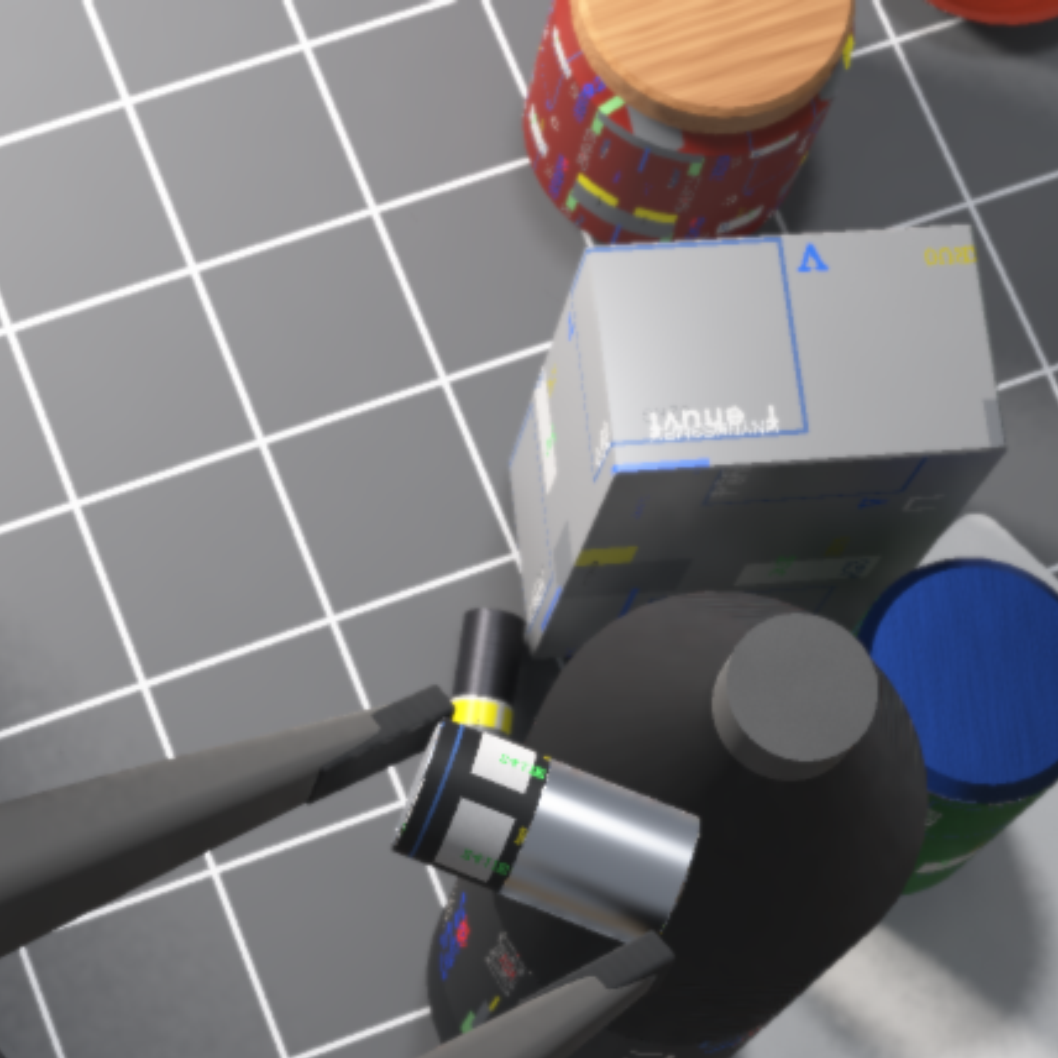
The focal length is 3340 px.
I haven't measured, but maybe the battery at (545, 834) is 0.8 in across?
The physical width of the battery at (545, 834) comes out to 1 in.
